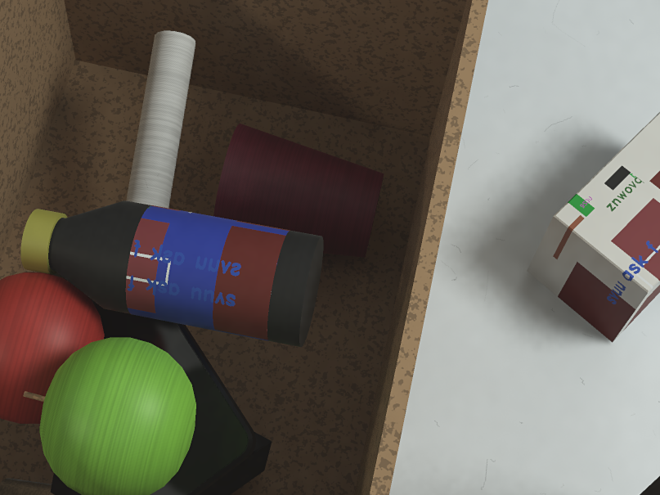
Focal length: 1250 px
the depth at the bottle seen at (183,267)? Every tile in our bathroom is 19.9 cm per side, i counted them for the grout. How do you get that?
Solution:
Physical size ≈ 14.1 cm
Edge pixels: (22, 237), (316, 292)
Size in the image = √((316 - 22)² + (292 - 237)²) = 299 px
Distance = focal length · physical size / size in the image = 1250 · 14.1 / 299 = 58.9 cm
